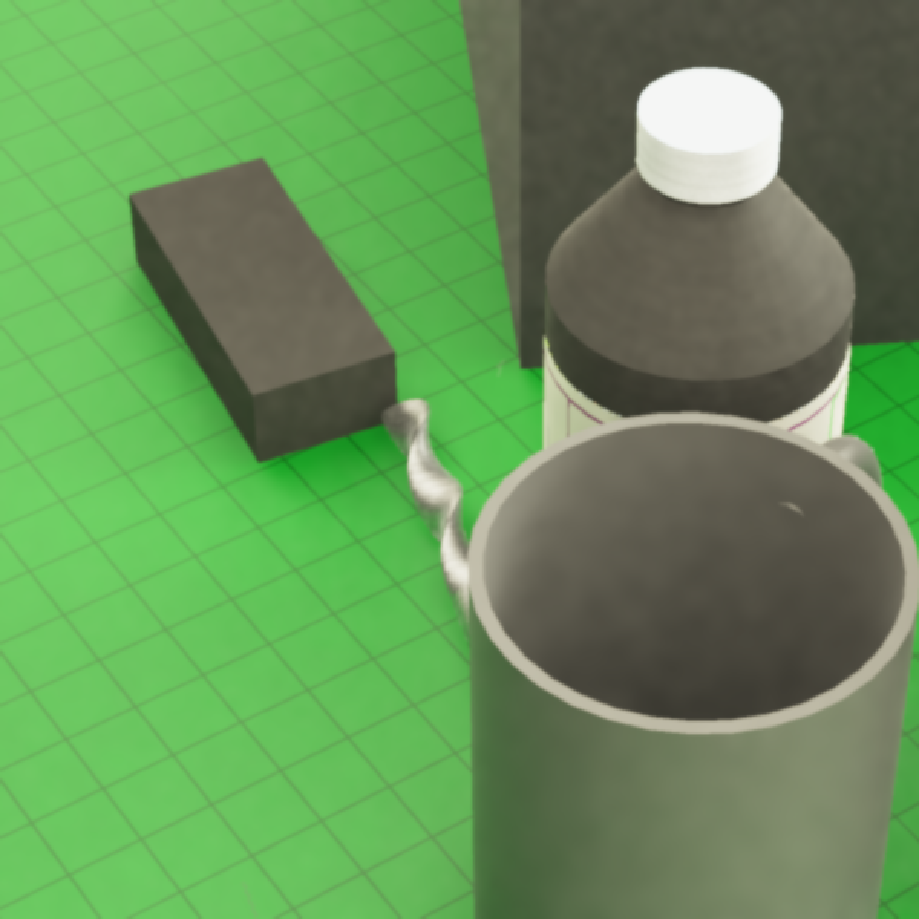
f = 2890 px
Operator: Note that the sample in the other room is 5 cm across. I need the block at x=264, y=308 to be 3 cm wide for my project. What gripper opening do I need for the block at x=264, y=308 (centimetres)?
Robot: Approximately 4 cm.
